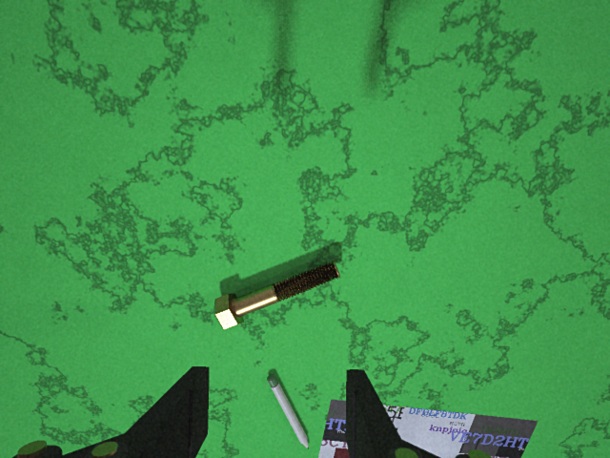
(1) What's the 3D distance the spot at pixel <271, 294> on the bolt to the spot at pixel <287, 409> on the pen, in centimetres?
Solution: 12.8cm.
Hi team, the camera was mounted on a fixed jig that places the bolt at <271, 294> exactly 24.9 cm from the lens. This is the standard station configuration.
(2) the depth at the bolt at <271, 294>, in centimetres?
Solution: 24.9cm.
